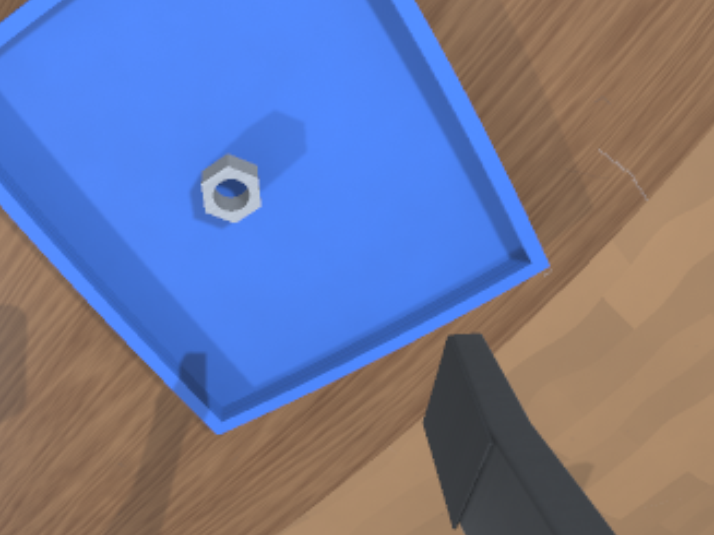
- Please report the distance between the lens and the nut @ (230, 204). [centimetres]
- approximately 24.8 cm
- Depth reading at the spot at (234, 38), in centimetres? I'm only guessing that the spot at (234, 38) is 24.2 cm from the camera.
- approximately 22.1 cm
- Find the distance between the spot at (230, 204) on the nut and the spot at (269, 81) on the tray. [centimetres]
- approximately 4.6 cm
